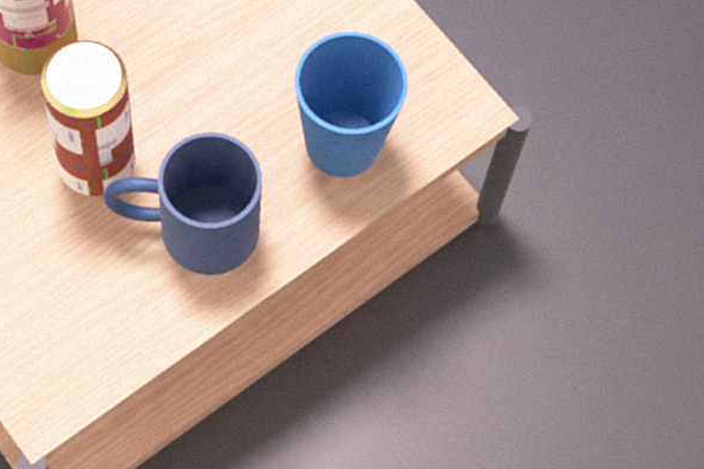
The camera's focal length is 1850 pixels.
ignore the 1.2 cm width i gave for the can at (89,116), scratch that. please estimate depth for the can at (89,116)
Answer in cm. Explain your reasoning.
True size ≈ 5.2 cm
Edge pixels: (49, 126), (130, 110)
Size in pixels = √((130 - 49)² + (126 - 110)²) = 83 px
Distance = focal length × true size / size in pixels = 1850 × 5.2 / 83 = 115.9 cm
